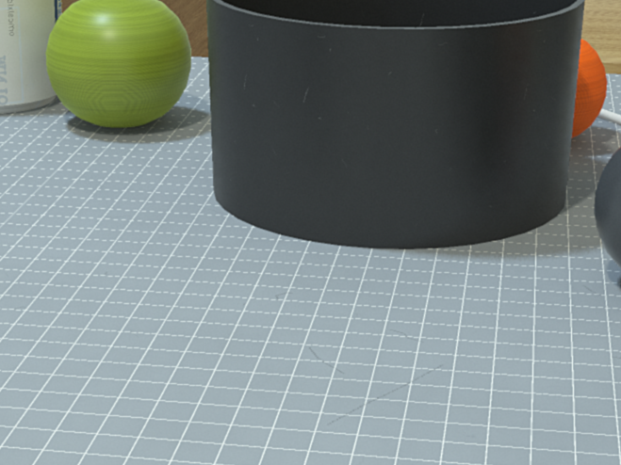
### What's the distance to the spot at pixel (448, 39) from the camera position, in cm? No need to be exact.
63 cm.

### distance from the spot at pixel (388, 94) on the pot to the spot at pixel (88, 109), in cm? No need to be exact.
23 cm.

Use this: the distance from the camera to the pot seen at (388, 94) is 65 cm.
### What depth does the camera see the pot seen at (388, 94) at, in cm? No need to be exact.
65 cm.

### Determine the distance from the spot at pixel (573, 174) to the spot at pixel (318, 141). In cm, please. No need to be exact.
17 cm.

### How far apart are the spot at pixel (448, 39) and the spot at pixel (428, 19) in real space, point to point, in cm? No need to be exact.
17 cm.

